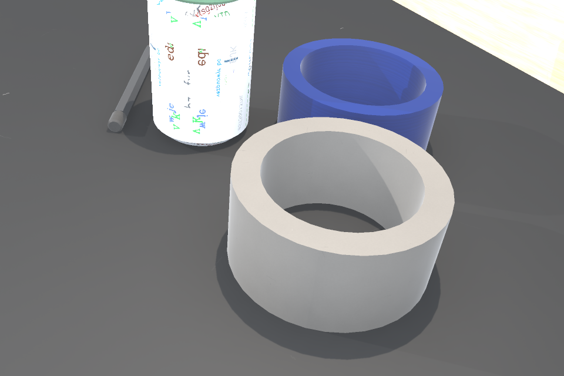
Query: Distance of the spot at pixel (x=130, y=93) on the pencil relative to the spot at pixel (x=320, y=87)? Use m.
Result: 0.126m
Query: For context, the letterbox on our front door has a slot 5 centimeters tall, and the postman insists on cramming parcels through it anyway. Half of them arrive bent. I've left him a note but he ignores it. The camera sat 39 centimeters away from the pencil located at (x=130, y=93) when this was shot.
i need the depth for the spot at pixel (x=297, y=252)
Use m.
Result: 0.239m
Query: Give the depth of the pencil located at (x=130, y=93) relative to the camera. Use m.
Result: 0.39m
